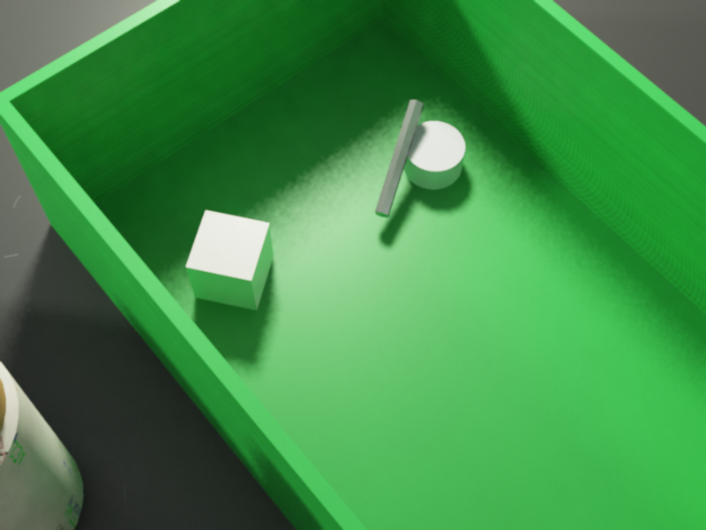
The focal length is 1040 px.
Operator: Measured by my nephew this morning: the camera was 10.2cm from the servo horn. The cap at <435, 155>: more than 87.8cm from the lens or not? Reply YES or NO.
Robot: NO
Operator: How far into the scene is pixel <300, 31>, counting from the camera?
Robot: 63.6cm
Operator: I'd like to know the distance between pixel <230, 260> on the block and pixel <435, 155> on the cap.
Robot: 14.1cm
